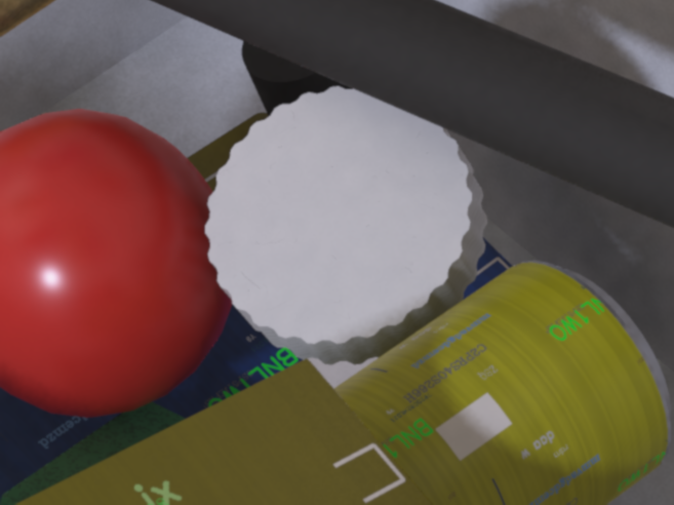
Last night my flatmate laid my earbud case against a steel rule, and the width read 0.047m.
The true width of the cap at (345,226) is 0.06m.
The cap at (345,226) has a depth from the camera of 0.829m.
